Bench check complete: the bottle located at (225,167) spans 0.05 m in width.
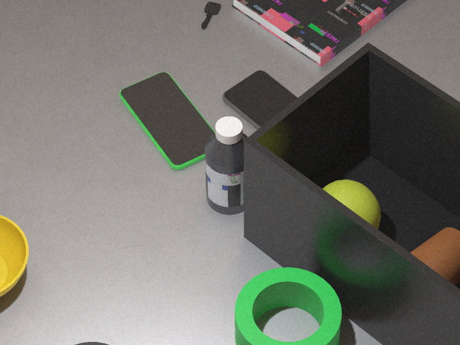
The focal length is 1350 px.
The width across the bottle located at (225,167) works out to 0.05 m.
